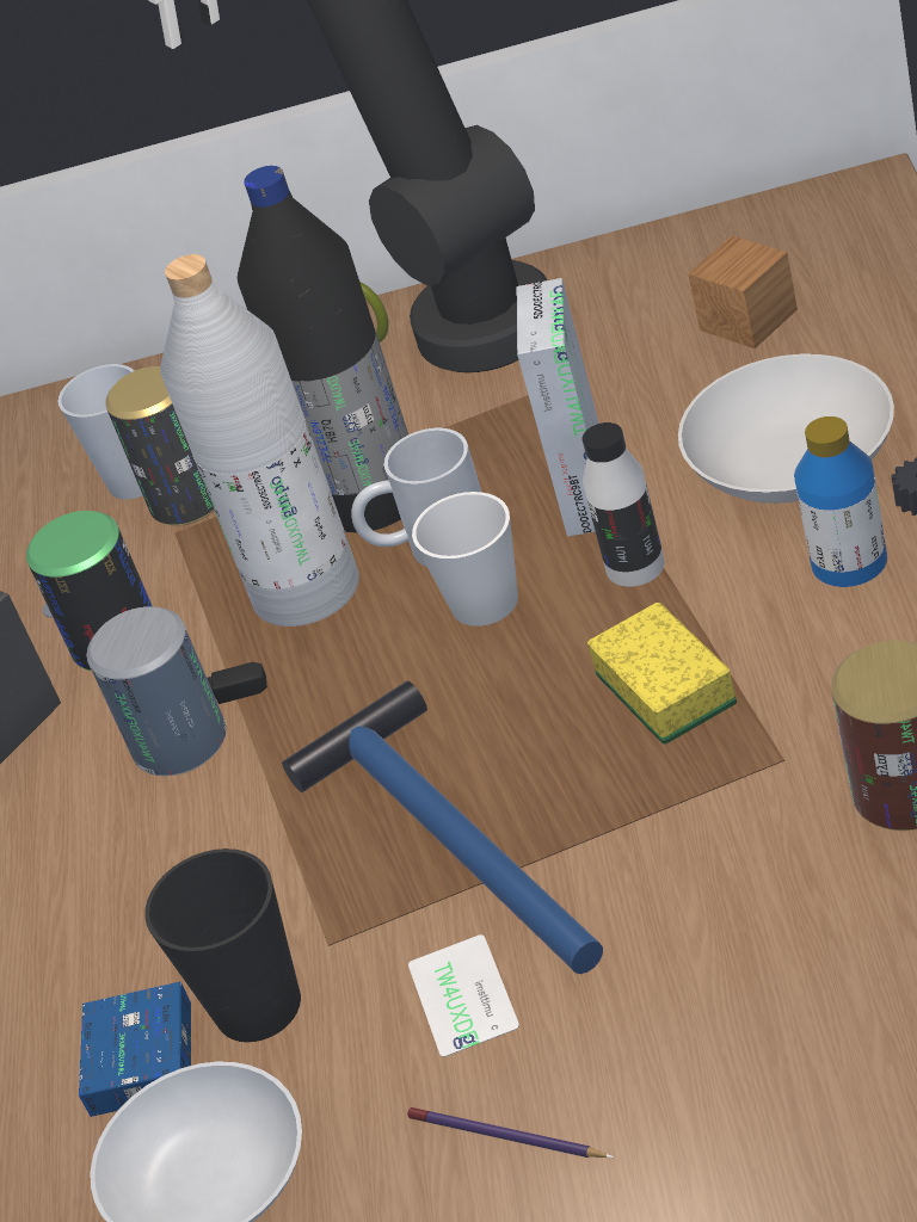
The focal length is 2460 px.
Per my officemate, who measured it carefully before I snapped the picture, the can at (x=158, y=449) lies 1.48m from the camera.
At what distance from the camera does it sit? 1.48m
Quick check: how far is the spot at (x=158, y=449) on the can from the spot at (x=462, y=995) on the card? 0.44m
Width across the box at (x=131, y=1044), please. 0.05m
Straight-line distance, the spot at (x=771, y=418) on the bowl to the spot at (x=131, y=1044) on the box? 0.54m
